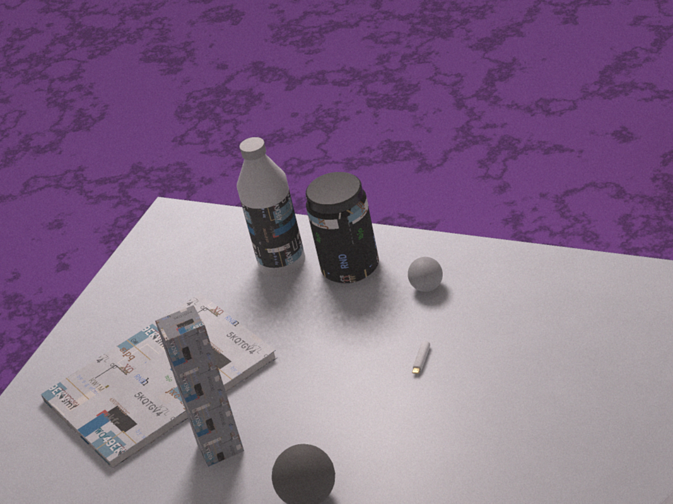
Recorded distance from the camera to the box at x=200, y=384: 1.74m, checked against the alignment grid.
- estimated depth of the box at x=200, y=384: 1.74m
